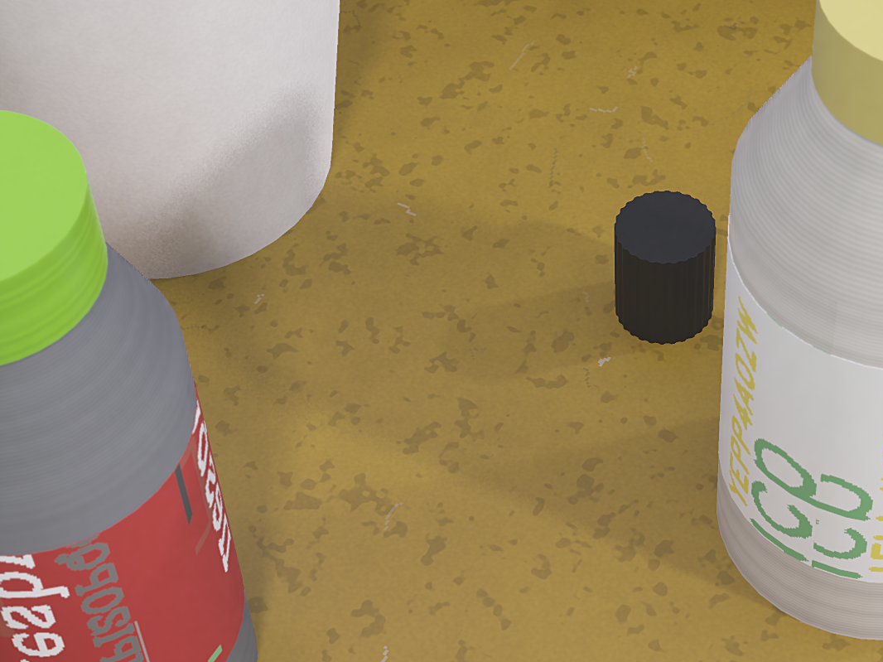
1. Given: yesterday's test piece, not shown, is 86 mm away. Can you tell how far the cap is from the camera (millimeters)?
About 348 millimetres.
